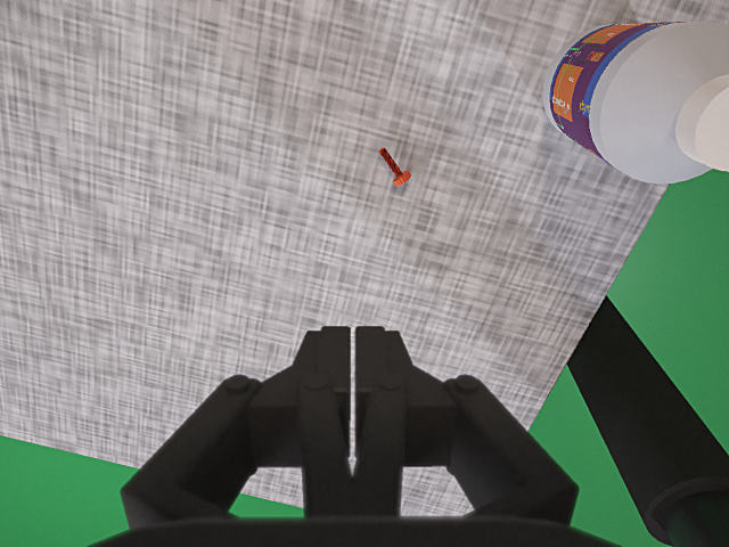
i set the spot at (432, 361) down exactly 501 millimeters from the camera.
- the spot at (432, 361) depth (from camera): 501 millimeters
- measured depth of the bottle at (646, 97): 243 millimeters
